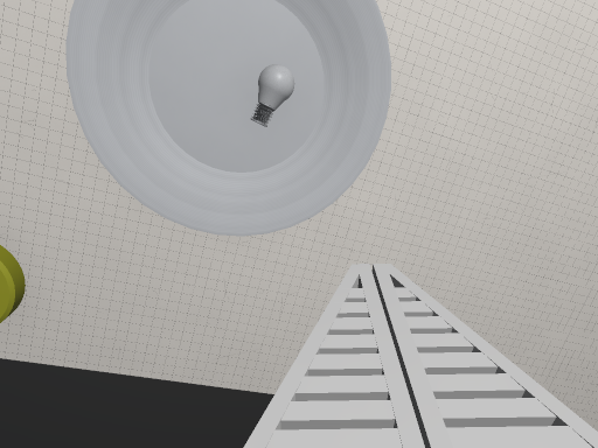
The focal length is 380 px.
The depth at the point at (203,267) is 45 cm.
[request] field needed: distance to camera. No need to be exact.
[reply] 45 cm
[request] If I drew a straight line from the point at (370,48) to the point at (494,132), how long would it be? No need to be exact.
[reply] 20 cm
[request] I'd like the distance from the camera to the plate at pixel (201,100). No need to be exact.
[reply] 40 cm
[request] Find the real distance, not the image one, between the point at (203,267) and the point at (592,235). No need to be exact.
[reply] 54 cm
